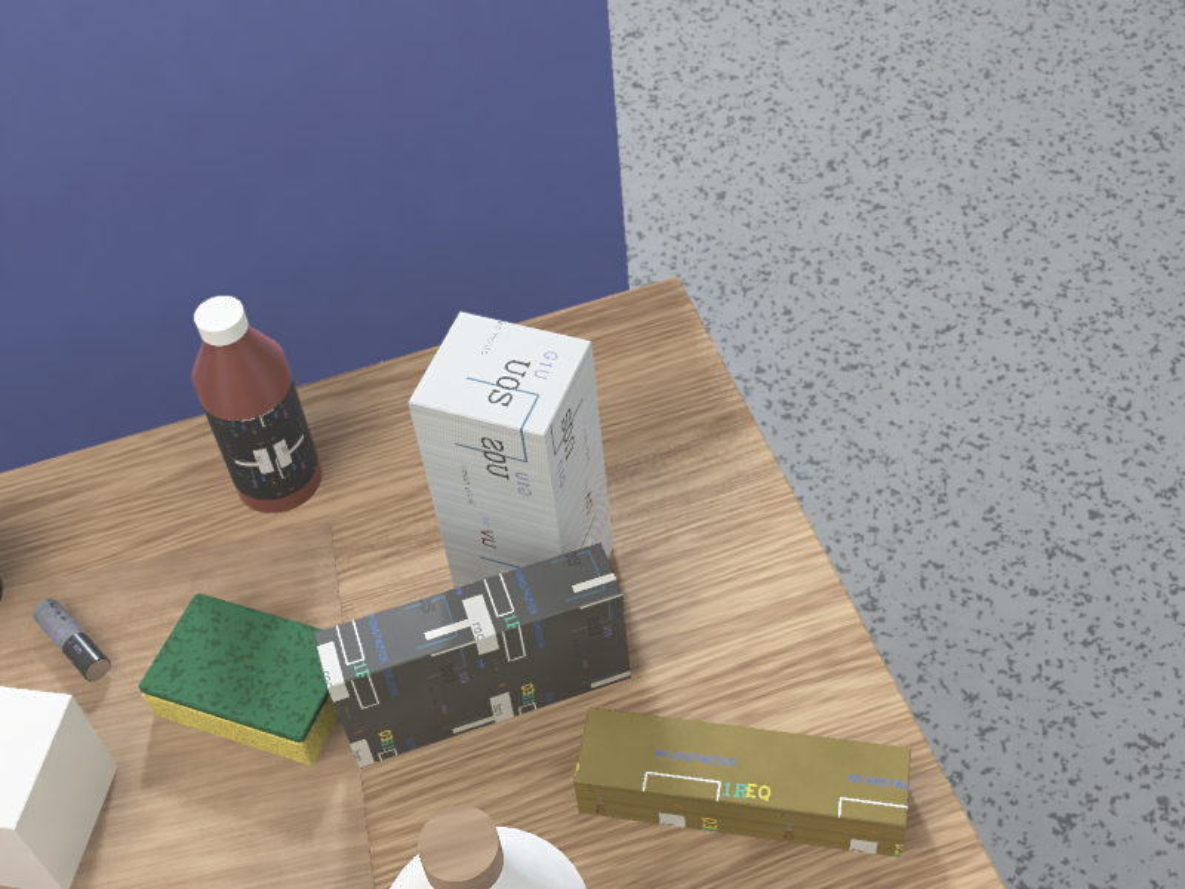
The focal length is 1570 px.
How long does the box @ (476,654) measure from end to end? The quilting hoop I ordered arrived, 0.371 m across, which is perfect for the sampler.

0.172 m

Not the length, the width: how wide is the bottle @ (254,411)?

0.058 m

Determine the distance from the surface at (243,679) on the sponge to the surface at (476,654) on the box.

0.157 m

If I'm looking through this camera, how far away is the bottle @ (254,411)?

0.994 m

